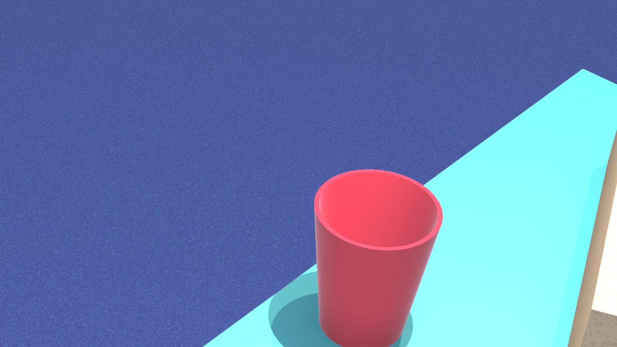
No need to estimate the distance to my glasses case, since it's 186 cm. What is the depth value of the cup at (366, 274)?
Roughly 84 cm.

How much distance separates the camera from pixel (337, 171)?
Roughly 260 cm.

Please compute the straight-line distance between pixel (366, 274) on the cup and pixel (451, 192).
Roughly 21 cm.

